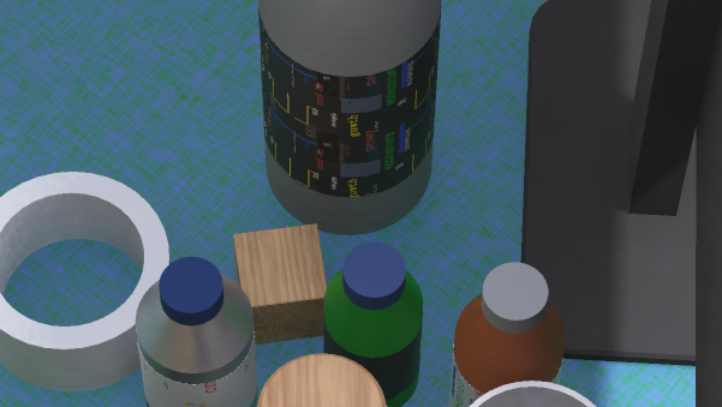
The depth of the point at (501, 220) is 146 centimeters.
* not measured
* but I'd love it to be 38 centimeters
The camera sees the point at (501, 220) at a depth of 146 centimeters.
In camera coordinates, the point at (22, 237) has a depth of 143 centimeters.
